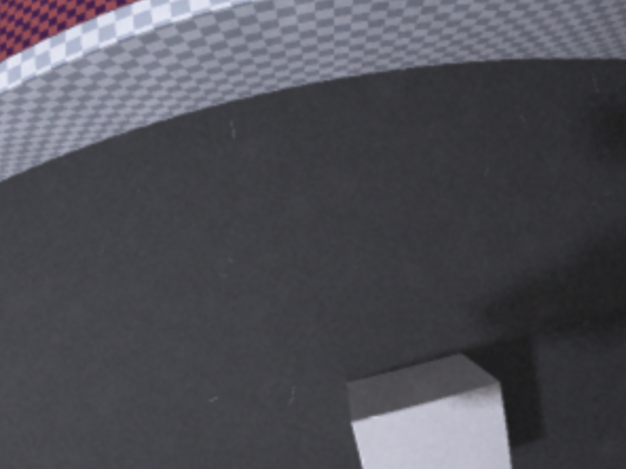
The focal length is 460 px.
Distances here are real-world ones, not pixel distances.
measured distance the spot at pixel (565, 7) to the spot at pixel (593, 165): 5.3 inches
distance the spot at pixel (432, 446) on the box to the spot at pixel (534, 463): 5.8 inches
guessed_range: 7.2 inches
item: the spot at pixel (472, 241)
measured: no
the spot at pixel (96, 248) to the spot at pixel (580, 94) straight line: 15.6 inches
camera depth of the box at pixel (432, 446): 8.9 inches
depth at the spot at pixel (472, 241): 12.3 inches
